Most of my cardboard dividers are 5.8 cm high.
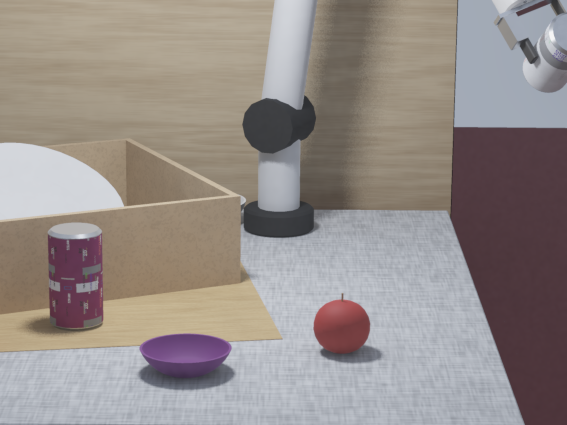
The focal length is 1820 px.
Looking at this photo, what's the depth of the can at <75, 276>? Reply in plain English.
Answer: 221 cm, roughly.
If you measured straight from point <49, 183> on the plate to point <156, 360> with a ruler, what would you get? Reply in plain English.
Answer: roughly 56 cm
